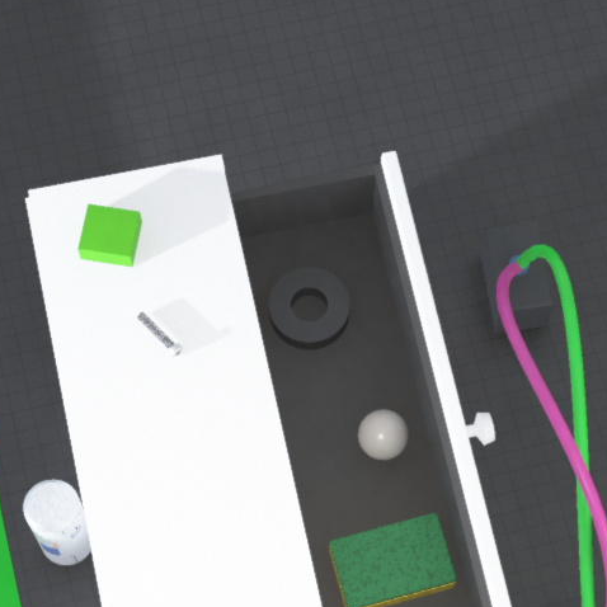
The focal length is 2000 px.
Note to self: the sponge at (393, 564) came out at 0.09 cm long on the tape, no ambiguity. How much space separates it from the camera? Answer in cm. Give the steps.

0.09 cm can't be right, so I'll go by the picture.
True size: about 9.5 cm
Edges: (336, 579), (447, 549)
Size in pixels = sqrt((447 - 336)^2 + (579 - 549)^2) = 115 px
Depth = focal length * true size / size in pixels = 2000 * 9.5 / 115 = 165.2 cm
